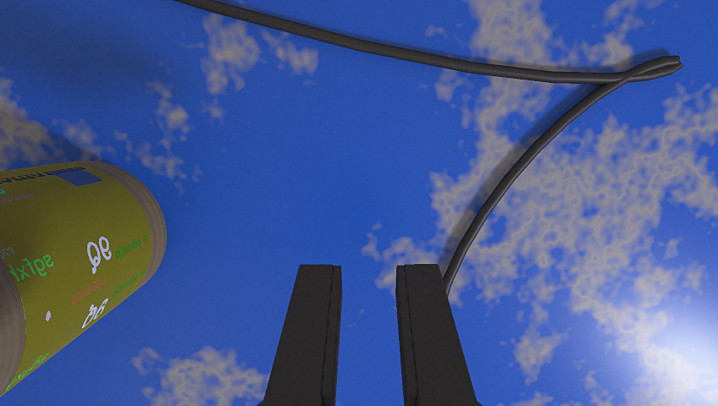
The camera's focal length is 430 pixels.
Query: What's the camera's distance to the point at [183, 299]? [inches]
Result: 8
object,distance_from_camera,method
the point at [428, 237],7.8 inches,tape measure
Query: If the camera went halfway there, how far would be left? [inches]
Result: 3.9
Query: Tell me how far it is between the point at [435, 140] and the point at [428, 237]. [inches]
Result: 1.7
